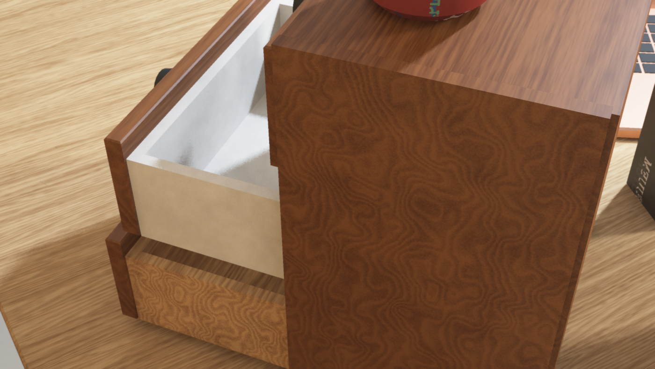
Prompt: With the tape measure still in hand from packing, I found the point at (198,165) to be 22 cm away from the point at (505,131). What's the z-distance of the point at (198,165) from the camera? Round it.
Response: 49 cm

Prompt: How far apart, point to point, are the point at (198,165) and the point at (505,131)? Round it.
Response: 22 cm

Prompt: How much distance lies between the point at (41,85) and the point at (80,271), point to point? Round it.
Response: 22 cm

